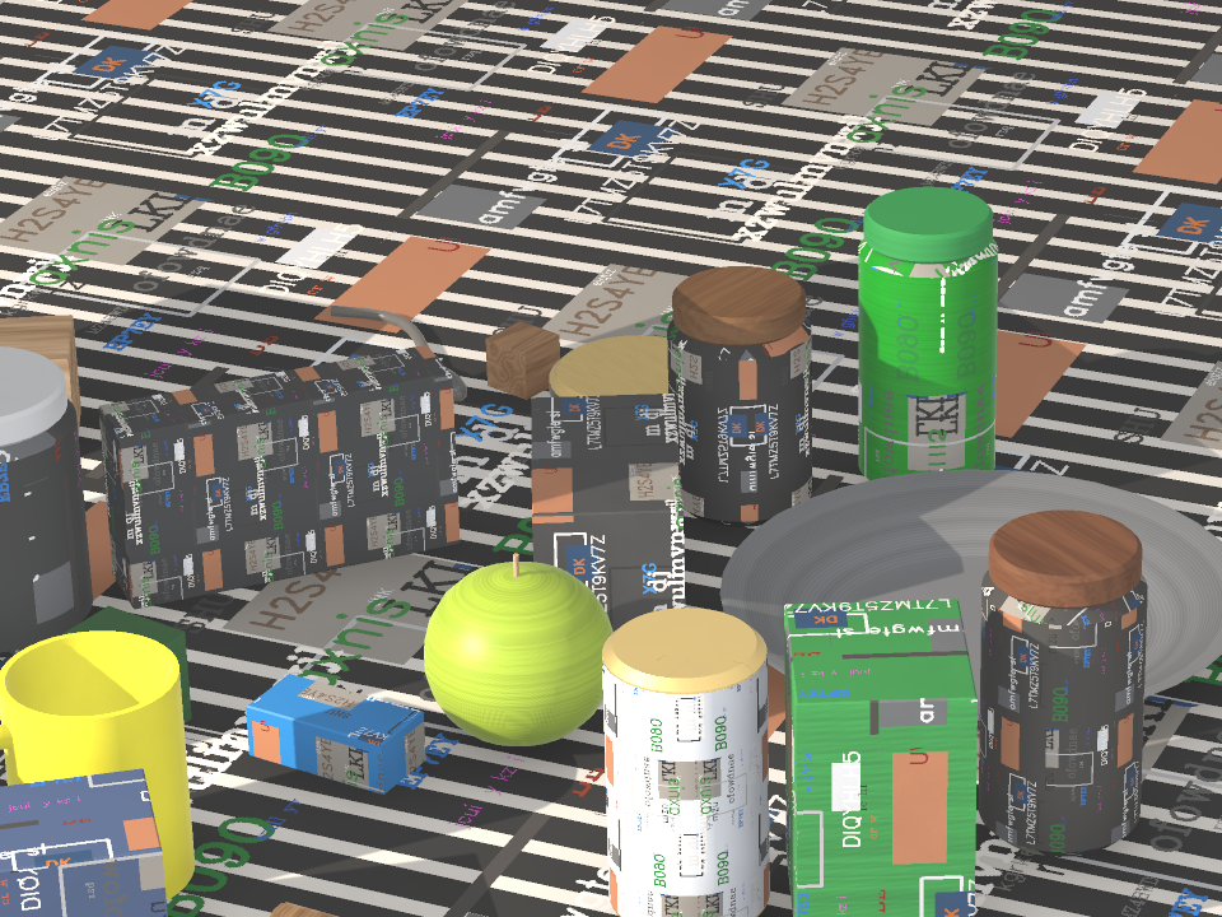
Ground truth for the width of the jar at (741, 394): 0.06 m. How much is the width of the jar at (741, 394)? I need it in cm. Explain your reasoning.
Actual size = 6.0 cm, as given
No estimate is needed, so the answer is 6.0 cm.
